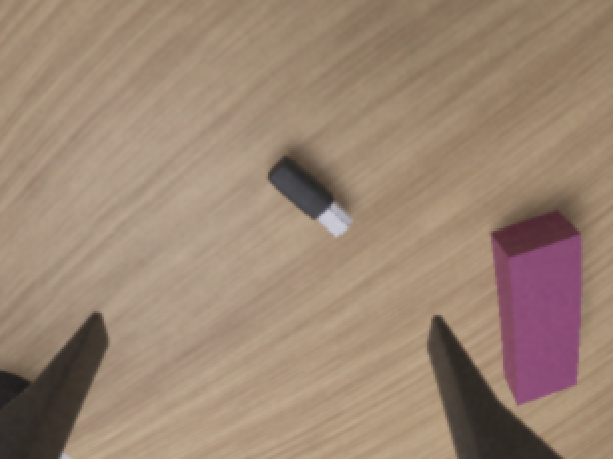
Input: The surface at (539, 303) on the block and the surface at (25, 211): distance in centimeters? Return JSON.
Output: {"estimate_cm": 29.1}
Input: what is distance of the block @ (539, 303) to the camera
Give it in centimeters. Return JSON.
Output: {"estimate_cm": 26}
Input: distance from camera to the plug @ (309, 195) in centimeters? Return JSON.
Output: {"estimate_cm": 24.1}
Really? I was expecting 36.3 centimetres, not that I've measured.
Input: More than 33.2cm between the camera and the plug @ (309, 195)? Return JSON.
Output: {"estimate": false}
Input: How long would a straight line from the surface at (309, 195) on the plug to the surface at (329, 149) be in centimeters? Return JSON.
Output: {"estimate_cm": 2.6}
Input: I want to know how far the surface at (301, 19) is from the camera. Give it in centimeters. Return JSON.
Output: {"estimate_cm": 21.7}
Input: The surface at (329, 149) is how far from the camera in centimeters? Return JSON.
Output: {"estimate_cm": 24.6}
